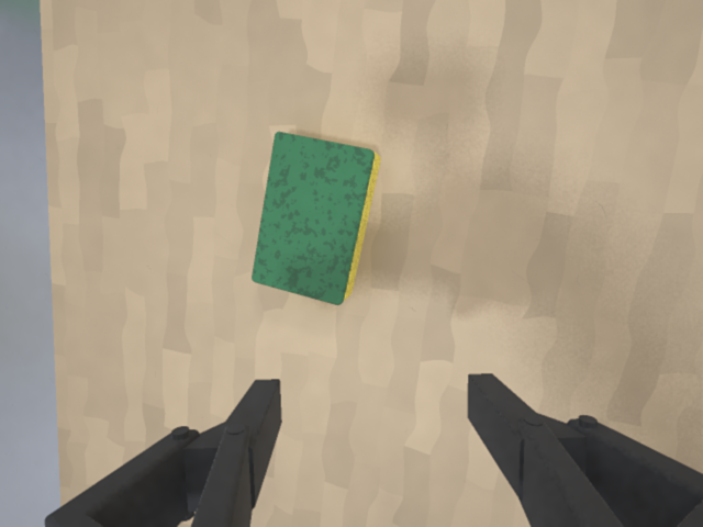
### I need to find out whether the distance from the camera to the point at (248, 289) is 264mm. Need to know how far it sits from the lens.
Depth: 258mm.

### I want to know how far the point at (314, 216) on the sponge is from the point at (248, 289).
The distance is about 80mm.

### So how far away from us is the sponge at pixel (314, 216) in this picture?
The depth is 212mm.

